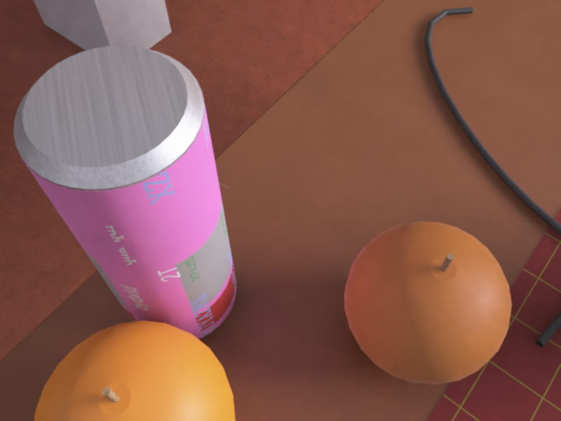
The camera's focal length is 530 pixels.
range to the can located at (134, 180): 14 centimeters.
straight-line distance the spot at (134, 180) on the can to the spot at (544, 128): 27 centimeters.
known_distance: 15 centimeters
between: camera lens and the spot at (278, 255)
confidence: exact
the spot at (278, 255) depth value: 15 centimeters.
